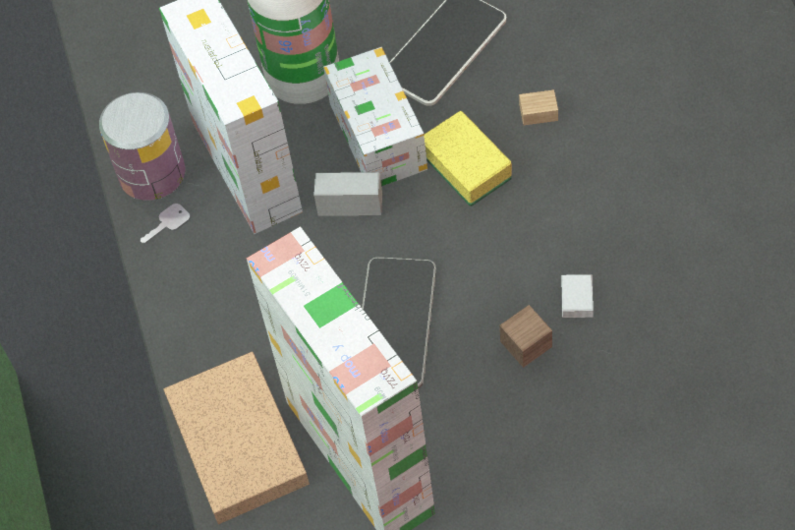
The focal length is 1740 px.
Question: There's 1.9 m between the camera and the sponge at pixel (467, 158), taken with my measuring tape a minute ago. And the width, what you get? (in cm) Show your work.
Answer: Depth = 190.0 cm (from the question)
Edge pixels: (444, 178), (487, 138)
Apparent span = sqrt((487 - 444)^2 + (178 - 138)^2) = 59 px
Actual span = depth * apparent span / focal length = 190.0 * 59 / 1740 = 6.4 cm
